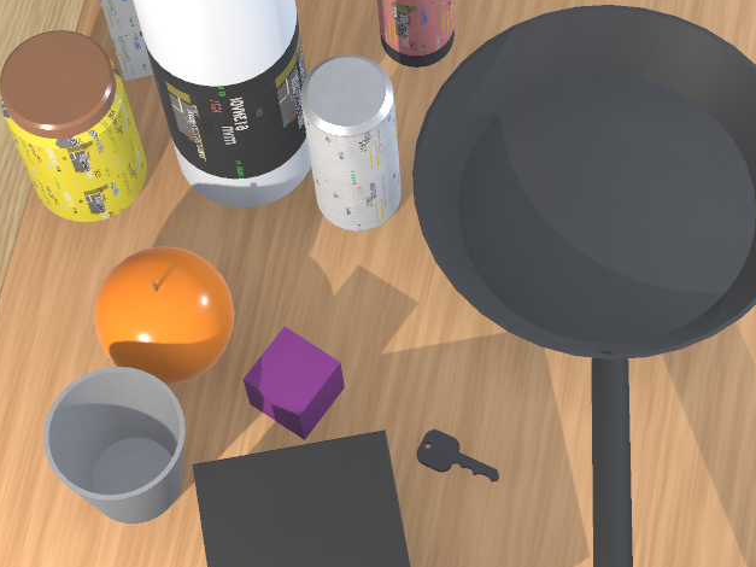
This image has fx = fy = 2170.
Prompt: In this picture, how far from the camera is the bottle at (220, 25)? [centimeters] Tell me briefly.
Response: Its depth is about 115.6 centimetres.

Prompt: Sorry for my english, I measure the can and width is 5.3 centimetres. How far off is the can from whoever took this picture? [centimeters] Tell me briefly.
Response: The depth is 130.1 centimetres.

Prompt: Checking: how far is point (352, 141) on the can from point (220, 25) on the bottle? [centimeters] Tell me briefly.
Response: It comes to 12.4 centimetres.

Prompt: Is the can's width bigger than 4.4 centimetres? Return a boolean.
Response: true

